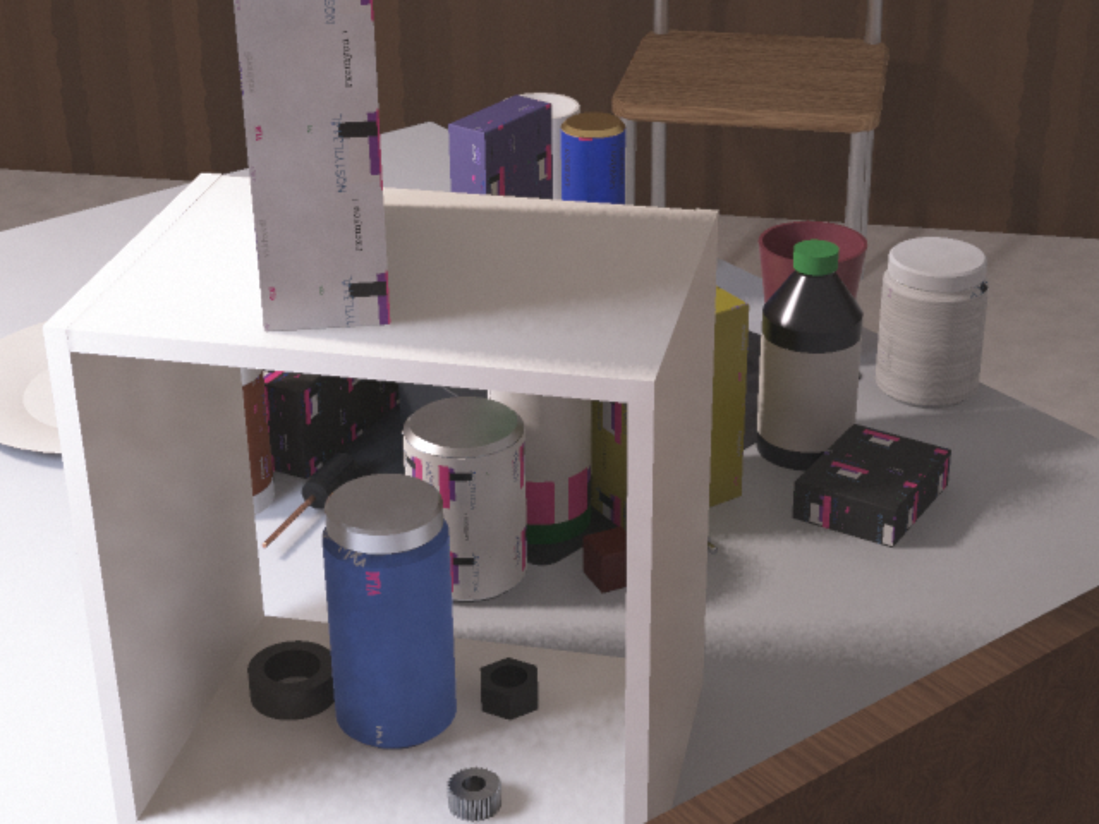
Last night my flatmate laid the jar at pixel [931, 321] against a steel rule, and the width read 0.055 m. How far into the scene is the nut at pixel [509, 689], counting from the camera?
roughly 0.791 m
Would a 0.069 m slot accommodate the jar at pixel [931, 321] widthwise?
yep
